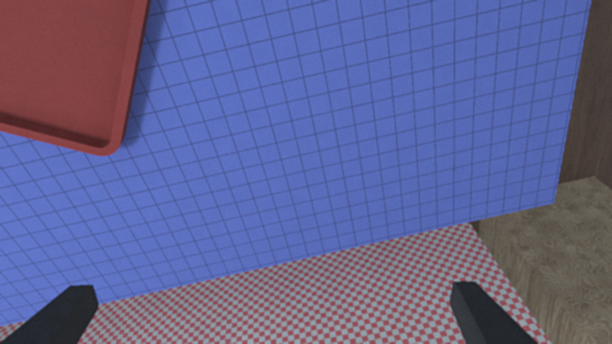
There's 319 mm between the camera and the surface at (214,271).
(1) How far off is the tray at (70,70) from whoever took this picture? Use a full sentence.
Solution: The camera depth at the tray at (70,70) is 222 mm.
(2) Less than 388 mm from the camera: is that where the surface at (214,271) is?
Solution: Yes.
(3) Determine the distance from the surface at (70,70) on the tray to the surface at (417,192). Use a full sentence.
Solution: Taking depth into account, the surface at (70,70) on the tray and the surface at (417,192) are 234 mm apart.
